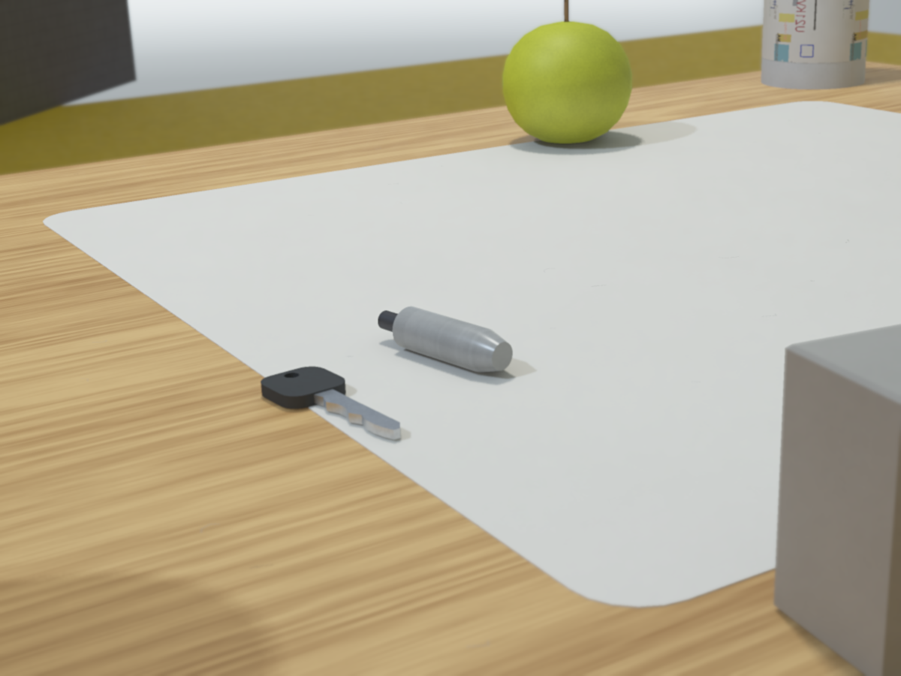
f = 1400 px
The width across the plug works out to 0.011 m.
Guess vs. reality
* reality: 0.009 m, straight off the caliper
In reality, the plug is 0.009 m wide.
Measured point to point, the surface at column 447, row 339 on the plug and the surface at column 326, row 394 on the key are 0.031 m apart.
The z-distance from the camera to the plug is 0.293 m.
